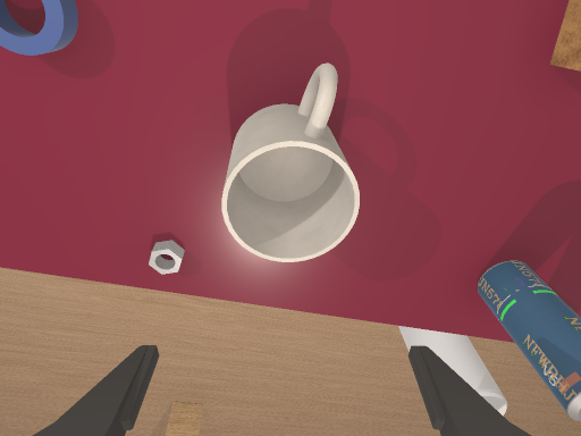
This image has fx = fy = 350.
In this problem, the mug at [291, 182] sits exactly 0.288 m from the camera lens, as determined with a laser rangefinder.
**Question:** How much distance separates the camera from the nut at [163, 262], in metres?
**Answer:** Depth: 0.32 m.

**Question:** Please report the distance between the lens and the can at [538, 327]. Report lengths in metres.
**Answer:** 0.288 m from the camera.

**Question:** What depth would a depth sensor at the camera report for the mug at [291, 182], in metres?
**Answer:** It's 0.288 m.

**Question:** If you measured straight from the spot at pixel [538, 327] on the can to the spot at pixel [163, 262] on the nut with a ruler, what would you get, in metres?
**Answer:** It comes to 0.322 m.

